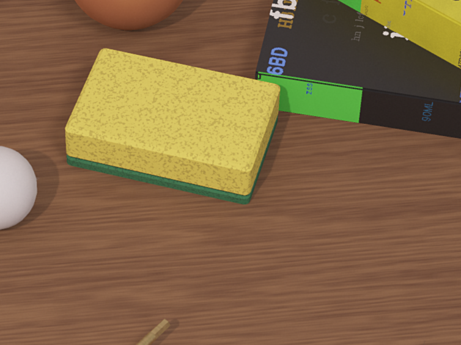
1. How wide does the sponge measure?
6.4 centimetres.
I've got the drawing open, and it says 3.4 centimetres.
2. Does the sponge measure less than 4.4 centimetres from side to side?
Yes.
